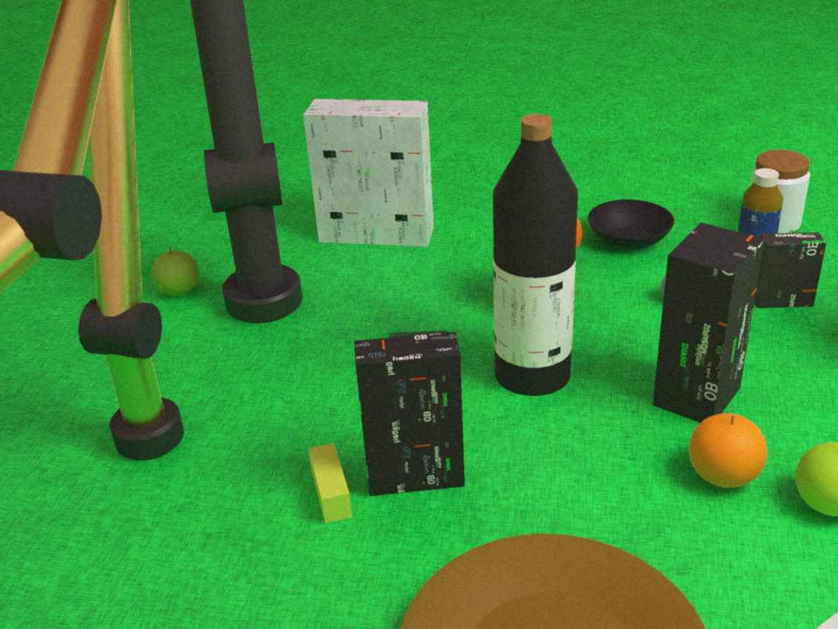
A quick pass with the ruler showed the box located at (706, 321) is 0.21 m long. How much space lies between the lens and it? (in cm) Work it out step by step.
True span = 21.0 cm (your figure)
Endpoints: (688, 418), (719, 227)
Span in the image = √((719 - 688)² + (418 - 227)²) = 193 px
Focal length ≈ 980 px
Distance = focal length · true span / span in the image = 980 · 21.0 / 193 = 106.6 cm
